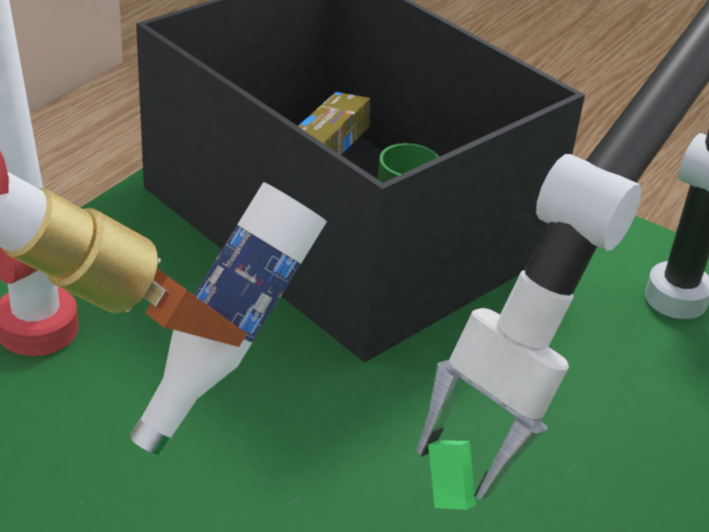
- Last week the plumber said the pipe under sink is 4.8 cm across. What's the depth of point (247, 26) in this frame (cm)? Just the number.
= 146.7
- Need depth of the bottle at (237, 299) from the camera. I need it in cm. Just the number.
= 95.8
